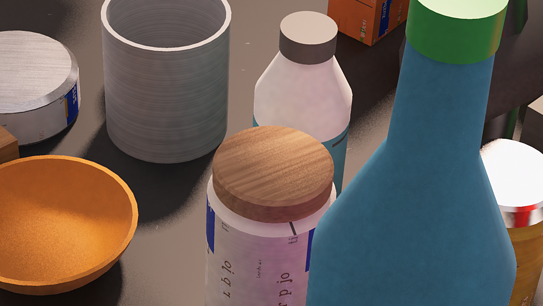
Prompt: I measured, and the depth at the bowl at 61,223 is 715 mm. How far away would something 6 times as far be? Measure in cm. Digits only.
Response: 429

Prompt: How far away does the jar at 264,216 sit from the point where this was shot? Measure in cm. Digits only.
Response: 58.6

